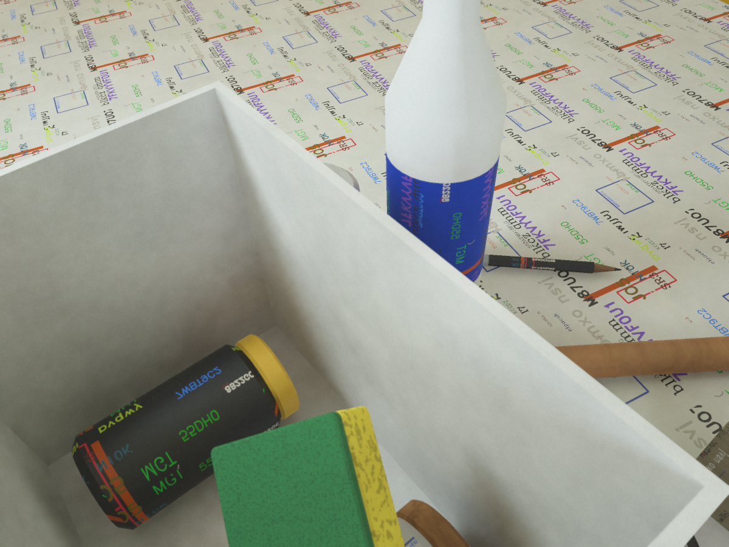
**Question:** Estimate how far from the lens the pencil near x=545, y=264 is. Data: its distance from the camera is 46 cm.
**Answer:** 46 cm

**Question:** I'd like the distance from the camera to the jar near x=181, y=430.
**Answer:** 32 cm

